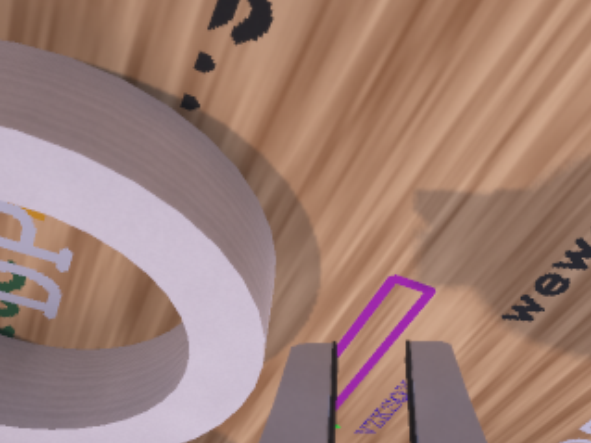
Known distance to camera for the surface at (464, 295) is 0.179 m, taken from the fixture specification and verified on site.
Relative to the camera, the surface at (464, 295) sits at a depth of 0.179 m.
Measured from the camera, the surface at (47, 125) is 0.122 m away.
